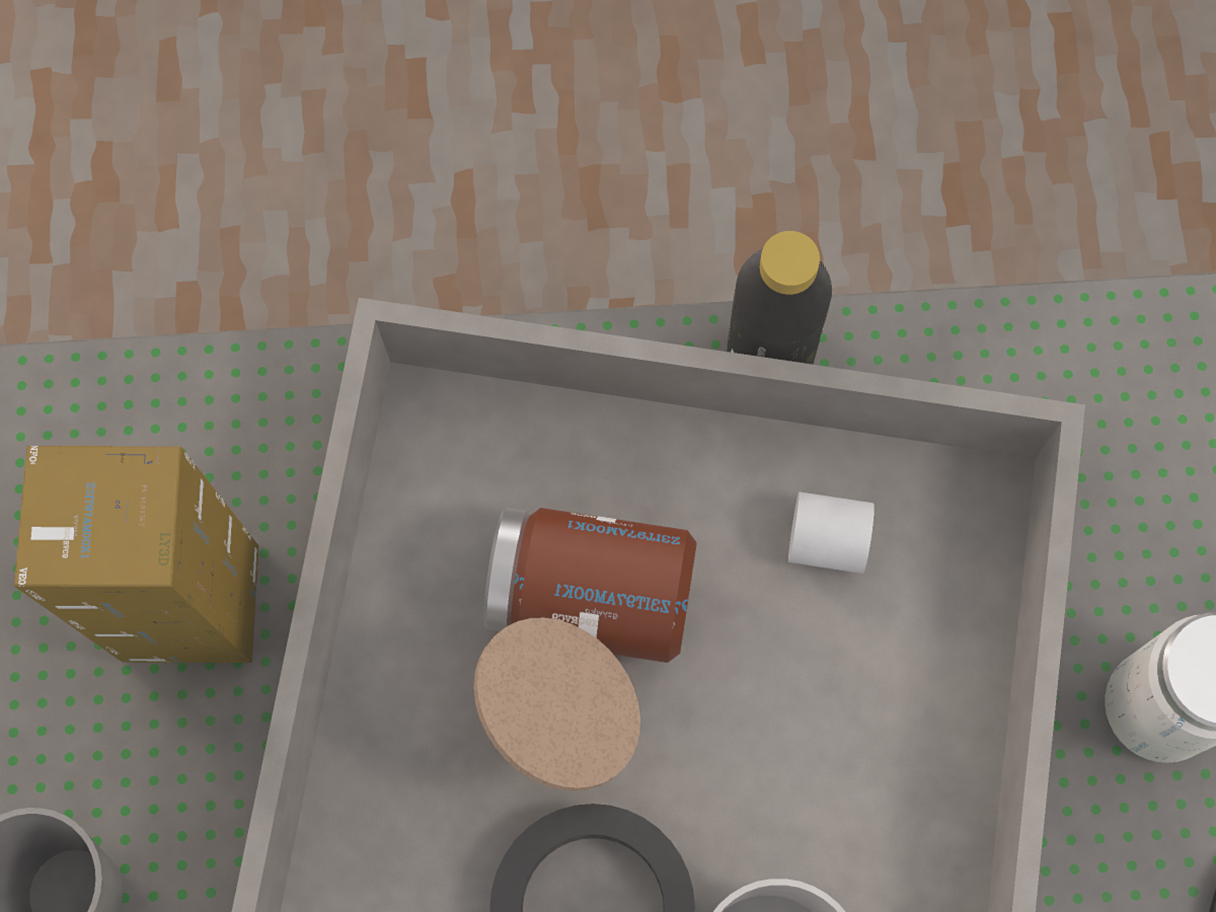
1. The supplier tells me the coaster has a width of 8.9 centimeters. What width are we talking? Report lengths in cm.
8.9
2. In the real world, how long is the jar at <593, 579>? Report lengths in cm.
10.2
